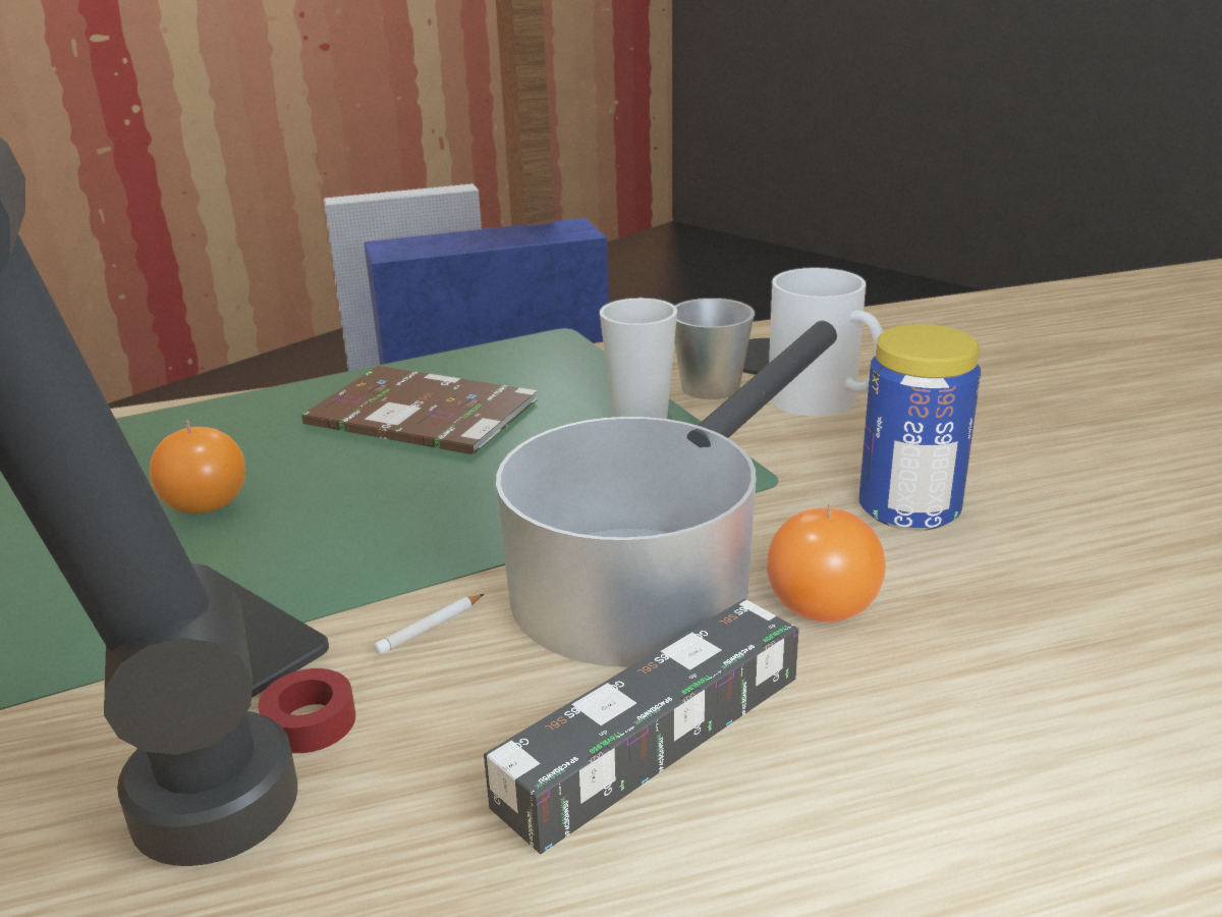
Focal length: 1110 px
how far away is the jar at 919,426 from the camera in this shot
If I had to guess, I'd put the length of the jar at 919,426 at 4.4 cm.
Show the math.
Real size ≈ 15.1 cm
Endpoints: (909, 529), (929, 325)
Apparent size = sqrt((929 - 909)^2 + (529 - 325)^2) = 205 px
Depth = focal length * real size / apparent size = 1110 * 15.1 / 205 = 81.8 cm
